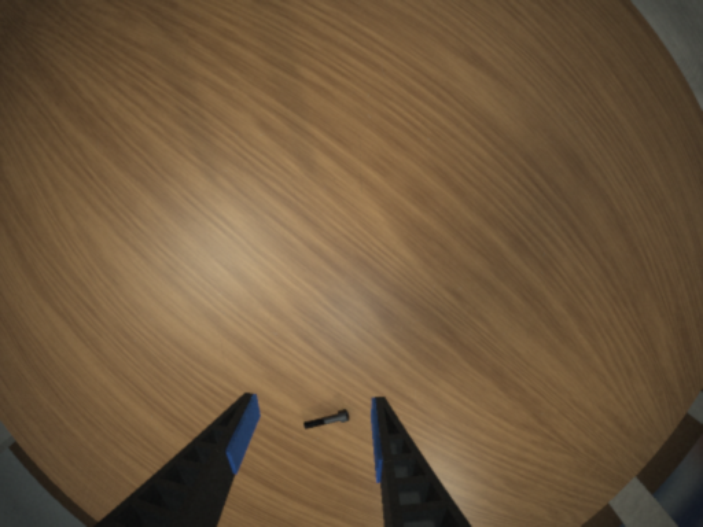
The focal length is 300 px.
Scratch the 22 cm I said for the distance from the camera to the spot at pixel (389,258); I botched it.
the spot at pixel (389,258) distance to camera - 18 cm.
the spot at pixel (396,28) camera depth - 15 cm.
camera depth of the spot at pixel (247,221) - 17 cm.
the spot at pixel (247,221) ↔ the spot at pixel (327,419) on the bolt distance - 14 cm.
